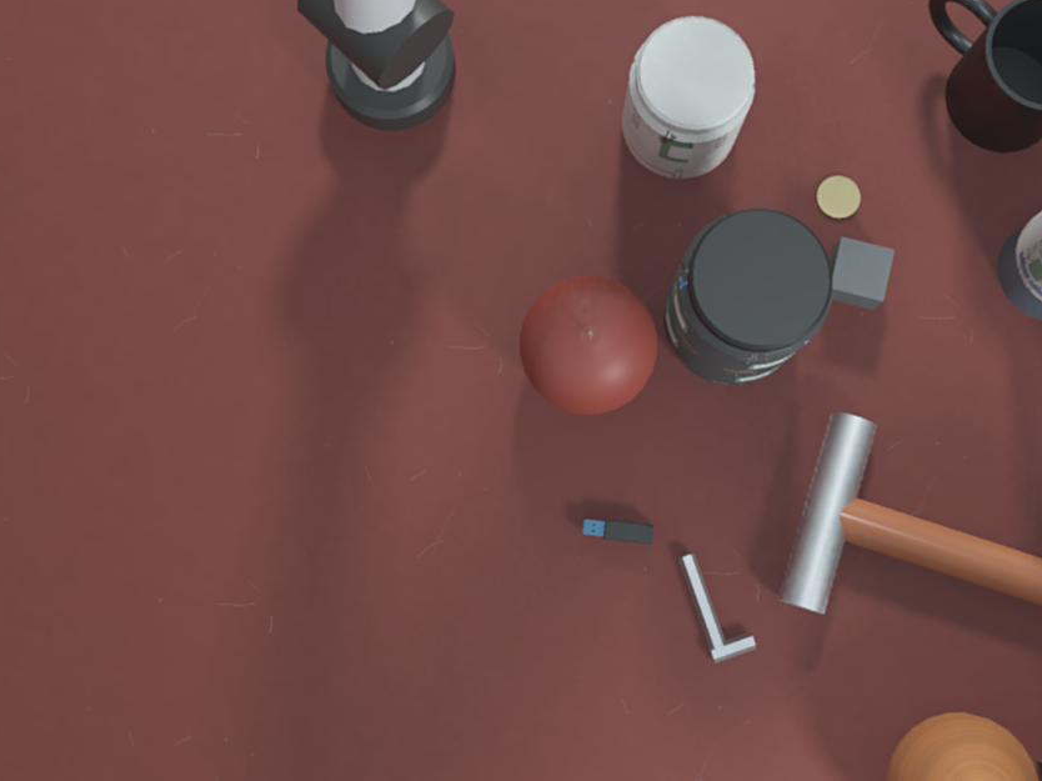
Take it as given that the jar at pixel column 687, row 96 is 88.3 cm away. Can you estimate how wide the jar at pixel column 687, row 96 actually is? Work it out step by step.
Distance ≈ 88.3 cm (your figure)
Edges: (629, 78), (745, 116)
Size in the image = sqrt((745 - 629)^2 + (116 - 78)^2) = 122 px
Focal length ≈ 1640 px
Actual size = distance * size in the image / focal length = 88.3 * 122 / 1640 = 6.6 cm
